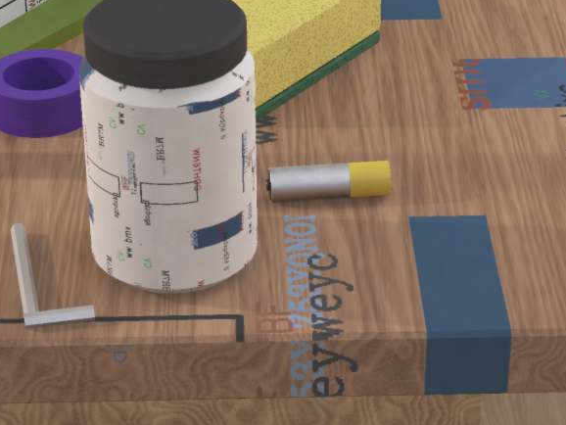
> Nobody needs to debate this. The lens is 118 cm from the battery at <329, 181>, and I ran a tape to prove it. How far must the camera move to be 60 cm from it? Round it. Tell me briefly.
Going by the figure you gave, it's 58 cm.
